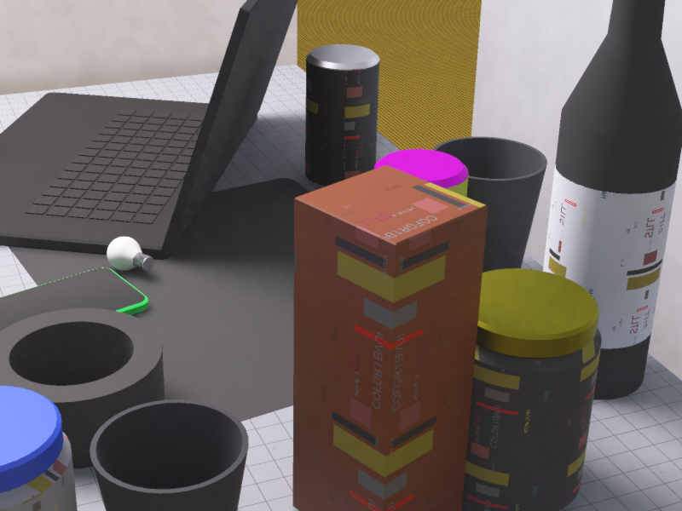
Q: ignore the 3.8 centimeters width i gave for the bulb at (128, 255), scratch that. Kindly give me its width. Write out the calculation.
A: Distance from the camera ≈ 91.4 cm
Edge pixels: (106, 253), (143, 253)
Apparent size = 143 − 106 = 37 px
Focal length ≈ 1170 px
Real size = distance from the camera × apparent size ÷ focal length = 91.4 × 37 ÷ 1170 = 2.9 cm
